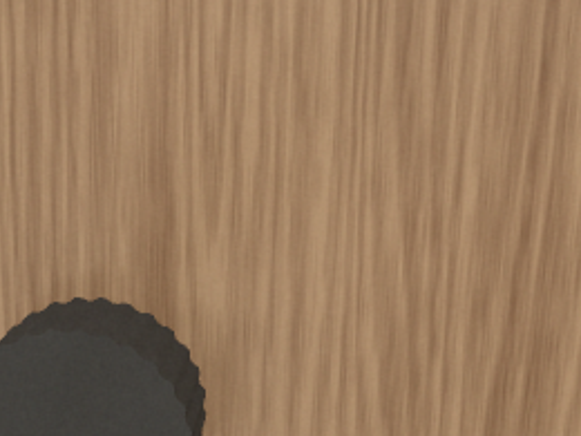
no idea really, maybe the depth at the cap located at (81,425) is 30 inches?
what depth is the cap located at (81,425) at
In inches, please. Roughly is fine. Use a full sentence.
The cap located at (81,425) is at a depth of 6 inches.
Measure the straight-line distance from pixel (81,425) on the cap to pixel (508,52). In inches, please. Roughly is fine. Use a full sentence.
Pixel (81,425) on the cap and pixel (508,52) are 3 inches apart.
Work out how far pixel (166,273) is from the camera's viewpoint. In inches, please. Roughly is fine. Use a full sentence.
Pixel (166,273) is at a depth of 6 inches.
